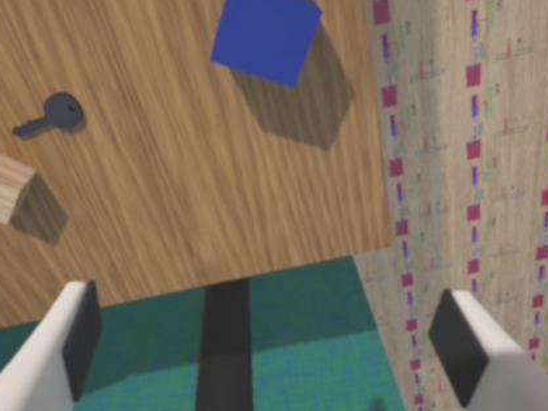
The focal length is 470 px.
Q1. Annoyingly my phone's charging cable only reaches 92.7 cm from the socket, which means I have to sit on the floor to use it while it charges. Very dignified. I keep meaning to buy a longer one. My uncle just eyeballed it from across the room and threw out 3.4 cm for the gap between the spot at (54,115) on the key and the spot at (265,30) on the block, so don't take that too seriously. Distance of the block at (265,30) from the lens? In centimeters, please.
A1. 22.1 cm.

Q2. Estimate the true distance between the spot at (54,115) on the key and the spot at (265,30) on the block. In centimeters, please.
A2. 14 cm.

